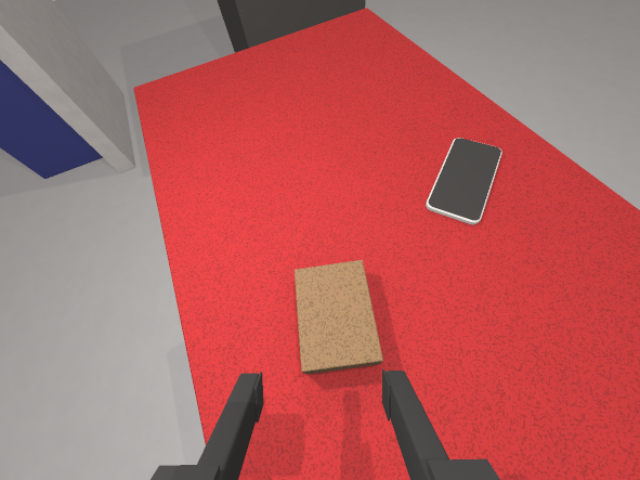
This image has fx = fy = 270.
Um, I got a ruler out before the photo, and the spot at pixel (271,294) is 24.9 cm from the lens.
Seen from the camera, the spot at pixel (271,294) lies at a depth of 24.9 cm.
